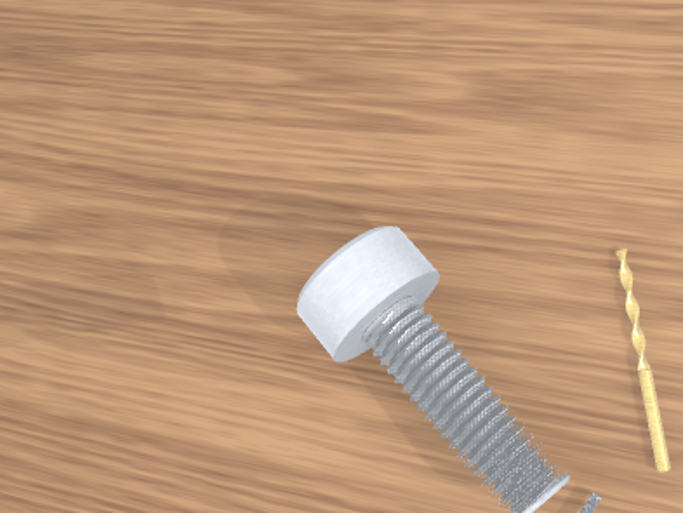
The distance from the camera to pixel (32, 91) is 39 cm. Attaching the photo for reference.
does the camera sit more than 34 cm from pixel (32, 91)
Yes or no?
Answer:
Yes.
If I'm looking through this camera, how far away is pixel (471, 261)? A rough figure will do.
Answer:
32 cm.
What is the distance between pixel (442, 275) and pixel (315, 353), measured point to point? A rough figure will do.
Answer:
5 cm.
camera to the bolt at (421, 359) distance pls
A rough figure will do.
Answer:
29 cm.
